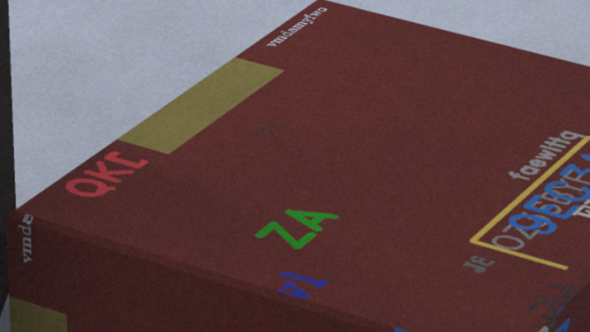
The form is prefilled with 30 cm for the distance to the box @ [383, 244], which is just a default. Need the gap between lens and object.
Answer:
approximately 37 cm
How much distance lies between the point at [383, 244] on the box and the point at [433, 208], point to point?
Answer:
approximately 1.2 cm
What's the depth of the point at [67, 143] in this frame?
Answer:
approximately 45.5 cm
